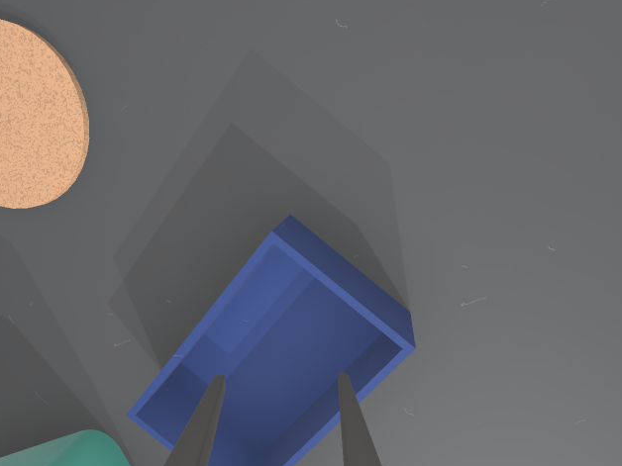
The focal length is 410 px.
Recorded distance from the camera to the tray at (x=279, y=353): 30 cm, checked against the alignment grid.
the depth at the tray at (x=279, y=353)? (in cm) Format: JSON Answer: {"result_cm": 30}
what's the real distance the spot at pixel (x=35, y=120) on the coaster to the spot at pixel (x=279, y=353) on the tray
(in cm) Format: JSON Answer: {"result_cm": 23.7}
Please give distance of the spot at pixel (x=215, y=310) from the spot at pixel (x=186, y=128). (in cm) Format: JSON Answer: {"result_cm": 12.3}
